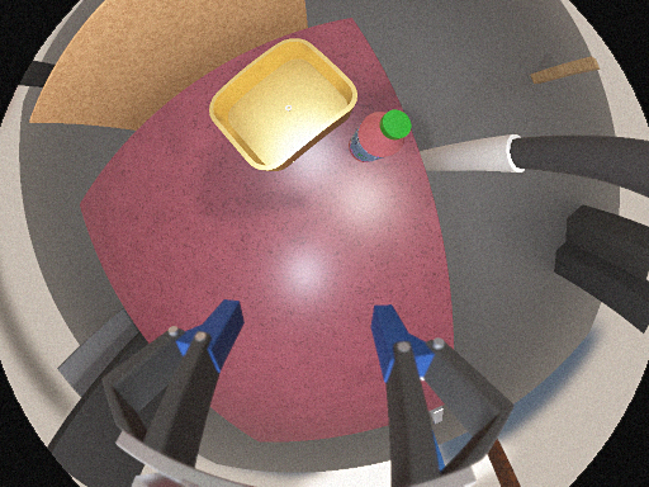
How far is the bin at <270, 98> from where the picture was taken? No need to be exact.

31 cm.

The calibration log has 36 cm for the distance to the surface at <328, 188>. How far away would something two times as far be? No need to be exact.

72 cm.

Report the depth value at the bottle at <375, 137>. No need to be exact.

21 cm.

